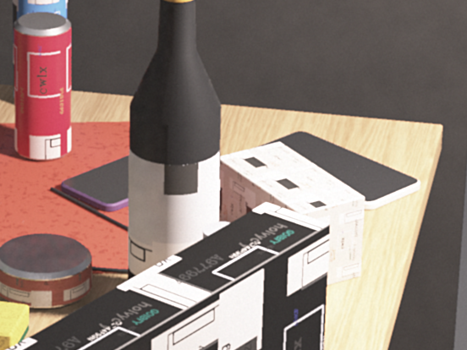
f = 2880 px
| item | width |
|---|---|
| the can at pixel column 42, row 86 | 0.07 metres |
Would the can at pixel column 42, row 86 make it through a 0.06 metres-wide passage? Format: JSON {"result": false}
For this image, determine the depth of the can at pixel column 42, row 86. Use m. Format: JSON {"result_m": 3.6}
